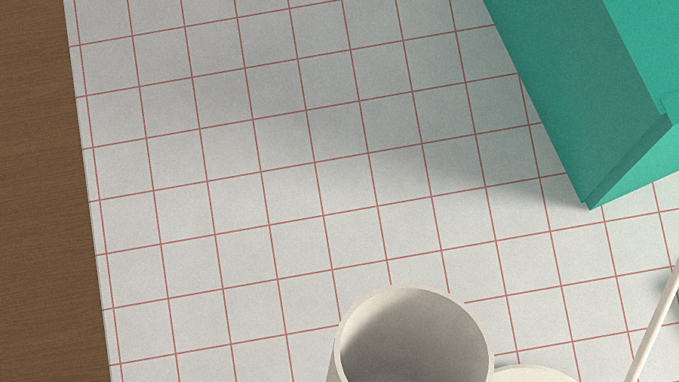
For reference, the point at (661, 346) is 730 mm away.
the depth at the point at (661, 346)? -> It's 730 mm.
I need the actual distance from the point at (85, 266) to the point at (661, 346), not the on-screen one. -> Straight line: 941 mm.
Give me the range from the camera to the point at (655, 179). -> The depth is 732 mm.
